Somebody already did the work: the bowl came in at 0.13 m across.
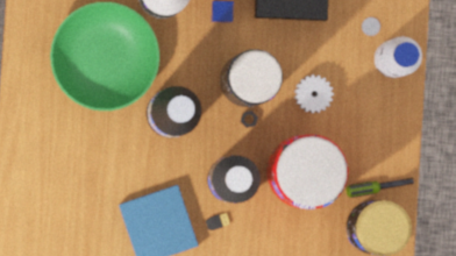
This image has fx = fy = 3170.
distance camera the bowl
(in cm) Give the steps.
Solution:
Actual size = 13.0 cm (from the question)
Opposite edges: (50, 57), (158, 57)
Apparent size = 158 - 50 = 108 px
Distance from the camera = focal length · actual size / apparent size = 3170 · 13.0 / 108 = 381.6 cm
